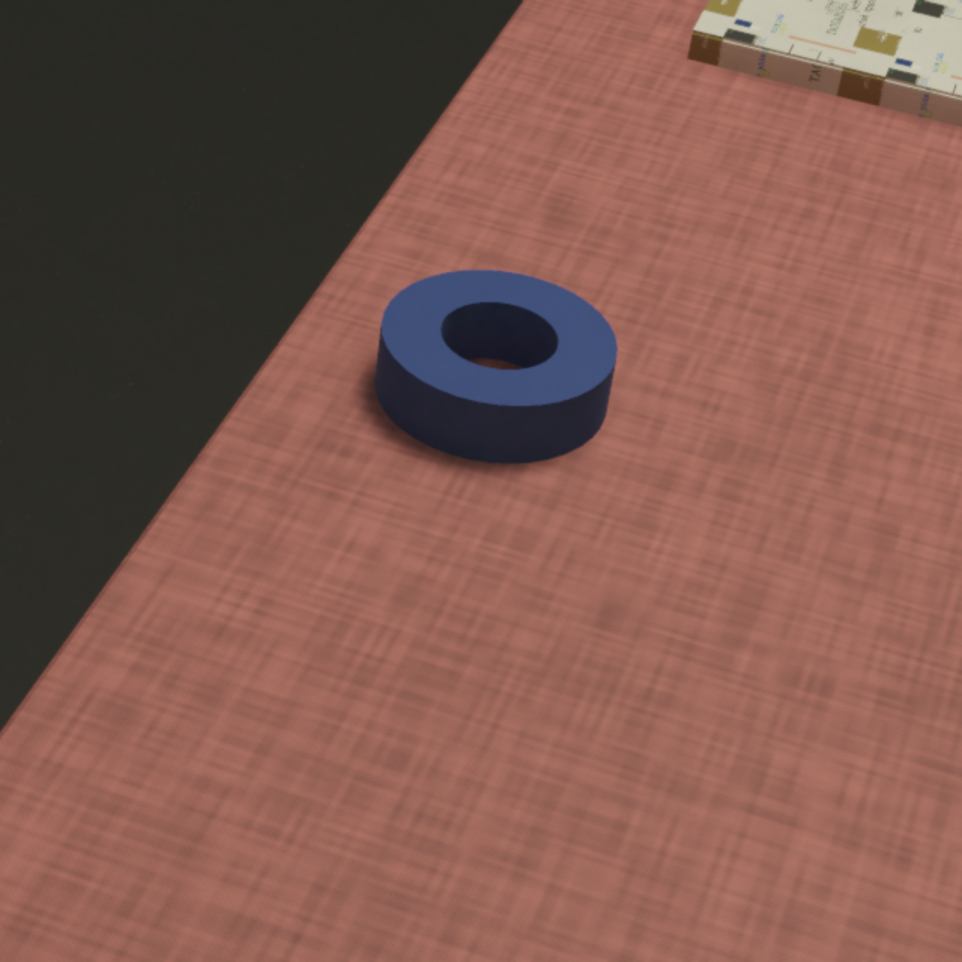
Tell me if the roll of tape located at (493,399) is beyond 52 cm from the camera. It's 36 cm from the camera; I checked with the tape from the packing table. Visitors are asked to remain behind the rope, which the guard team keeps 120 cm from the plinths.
no
